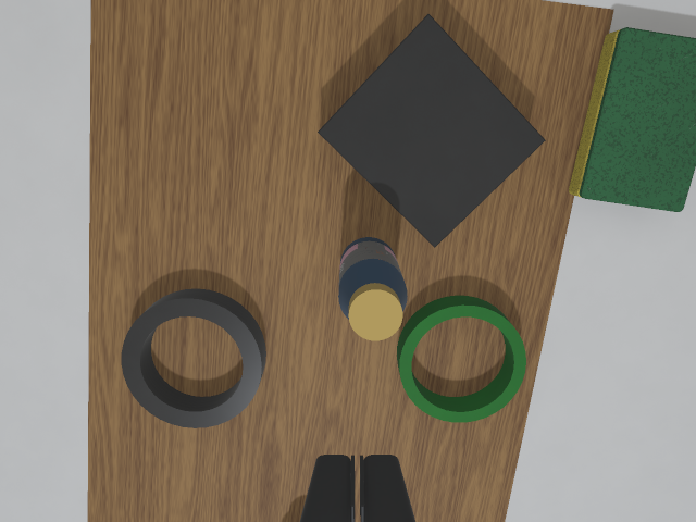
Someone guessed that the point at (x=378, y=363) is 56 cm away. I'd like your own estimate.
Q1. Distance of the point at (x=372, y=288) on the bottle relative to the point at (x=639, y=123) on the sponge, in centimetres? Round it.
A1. A straight line from the point at (x=639, y=123) on the sponge to the point at (x=372, y=288) on the bottle would be 22 cm long.

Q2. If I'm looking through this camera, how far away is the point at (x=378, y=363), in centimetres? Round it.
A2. The distance between the lens and the point at (x=378, y=363) is 44 cm.

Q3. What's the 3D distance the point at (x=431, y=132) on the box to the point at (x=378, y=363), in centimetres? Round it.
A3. The Euclidean distance from the point at (x=431, y=132) on the box to the point at (x=378, y=363) measures 18 cm.

